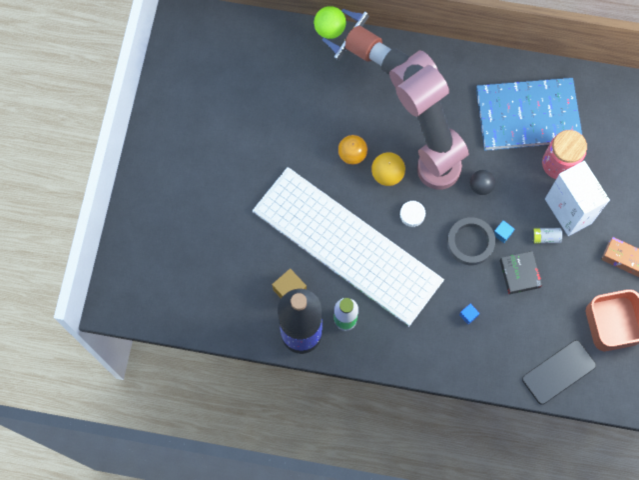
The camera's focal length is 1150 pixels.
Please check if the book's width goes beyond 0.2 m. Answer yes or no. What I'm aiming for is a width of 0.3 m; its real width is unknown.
No
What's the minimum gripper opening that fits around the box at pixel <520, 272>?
0.07 m
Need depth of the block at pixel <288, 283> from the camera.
2.49 m
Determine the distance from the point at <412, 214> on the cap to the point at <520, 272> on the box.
0.27 m
